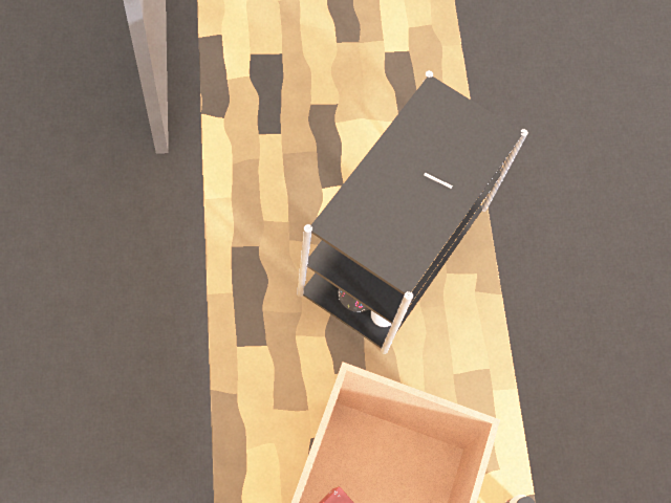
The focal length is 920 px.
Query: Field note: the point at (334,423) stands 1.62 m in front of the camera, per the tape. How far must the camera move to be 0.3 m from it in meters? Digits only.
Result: 1.32
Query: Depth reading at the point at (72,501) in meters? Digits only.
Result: 2.2
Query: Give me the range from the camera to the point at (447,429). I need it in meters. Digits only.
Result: 1.54
